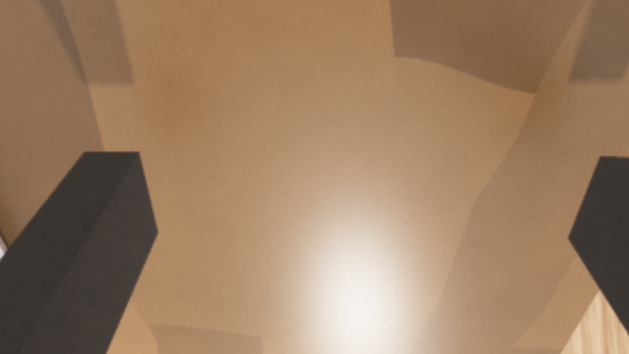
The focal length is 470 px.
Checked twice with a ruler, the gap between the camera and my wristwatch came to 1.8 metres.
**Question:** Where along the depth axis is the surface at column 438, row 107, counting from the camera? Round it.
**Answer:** approx. 0.12 metres

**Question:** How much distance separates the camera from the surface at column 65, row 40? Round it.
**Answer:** approx. 0.11 metres

